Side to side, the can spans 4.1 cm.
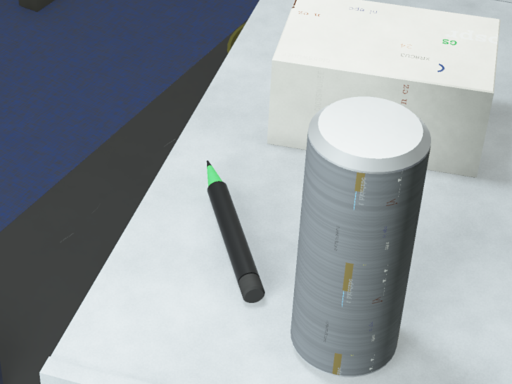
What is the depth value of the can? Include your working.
True size = 4.1 cm (your figure)
Edge pixels: (299, 227), (413, 246)
Apparent size = sqrt((413 - 299)^2 + (246 - 227)^2) = 116 px
Focal length: about 1150 px
Distance from the camera = focal length * true size / apparent size = 1150 * 4.1 / 116 = 40.6 cm
